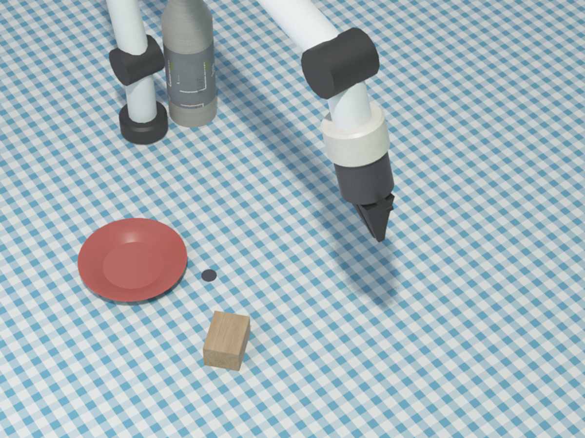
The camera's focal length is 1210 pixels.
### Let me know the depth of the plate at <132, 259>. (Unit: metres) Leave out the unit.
1.71

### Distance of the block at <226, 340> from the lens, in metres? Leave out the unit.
1.57

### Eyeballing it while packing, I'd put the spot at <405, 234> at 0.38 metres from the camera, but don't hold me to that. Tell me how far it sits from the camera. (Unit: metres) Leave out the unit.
1.75

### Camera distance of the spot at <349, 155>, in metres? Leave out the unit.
1.31

